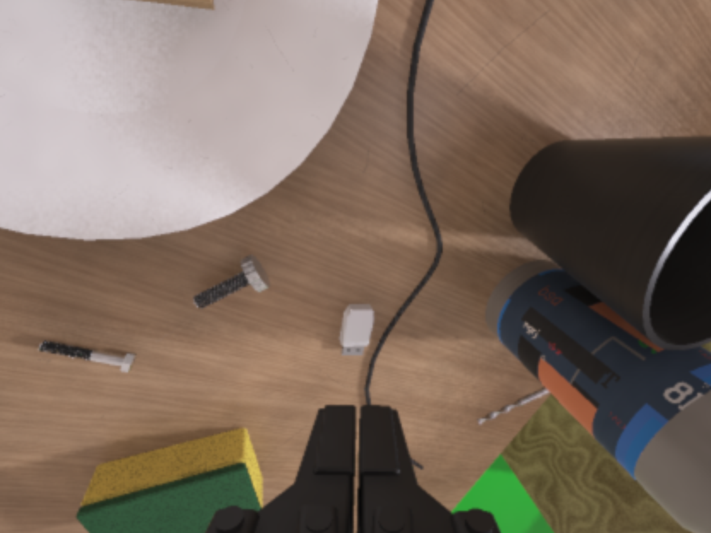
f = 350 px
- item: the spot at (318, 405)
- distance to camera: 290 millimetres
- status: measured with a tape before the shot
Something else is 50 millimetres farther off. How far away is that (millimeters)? 340 millimetres
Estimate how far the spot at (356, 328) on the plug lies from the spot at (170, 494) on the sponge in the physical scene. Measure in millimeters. 169 millimetres
